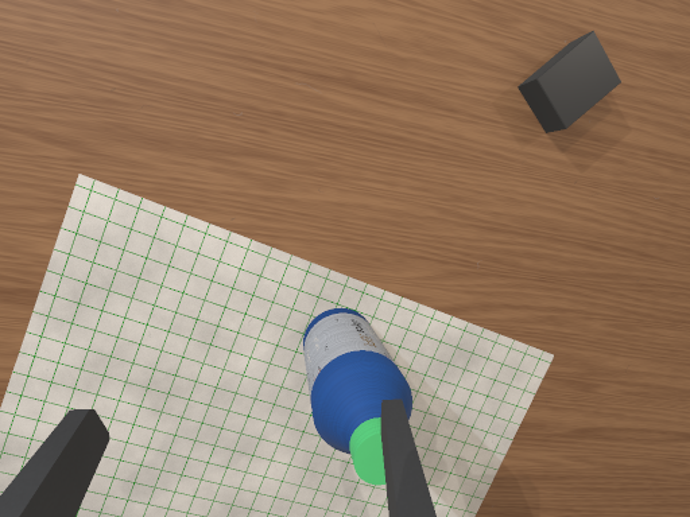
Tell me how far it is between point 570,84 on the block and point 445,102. 0.099 meters
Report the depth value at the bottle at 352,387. 0.228 meters
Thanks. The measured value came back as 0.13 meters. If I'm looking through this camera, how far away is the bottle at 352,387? 0.13 meters
